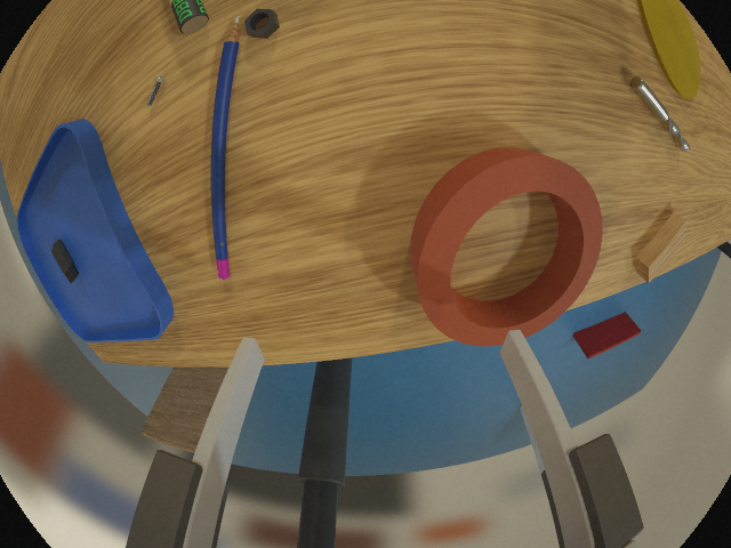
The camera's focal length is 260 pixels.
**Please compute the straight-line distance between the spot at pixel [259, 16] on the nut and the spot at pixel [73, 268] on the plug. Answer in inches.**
10.1

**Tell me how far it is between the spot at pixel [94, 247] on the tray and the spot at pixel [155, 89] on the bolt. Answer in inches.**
5.5

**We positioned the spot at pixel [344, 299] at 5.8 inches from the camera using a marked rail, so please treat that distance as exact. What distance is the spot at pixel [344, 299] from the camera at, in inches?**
5.8

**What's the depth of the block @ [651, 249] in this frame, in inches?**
4.5

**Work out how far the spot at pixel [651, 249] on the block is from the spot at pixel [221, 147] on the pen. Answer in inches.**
11.5

